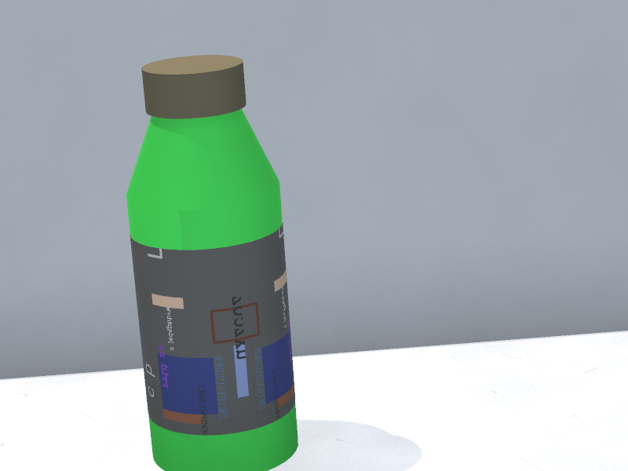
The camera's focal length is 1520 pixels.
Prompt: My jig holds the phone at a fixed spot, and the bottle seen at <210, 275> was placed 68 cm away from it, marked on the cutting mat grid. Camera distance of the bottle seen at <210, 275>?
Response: 68 cm.

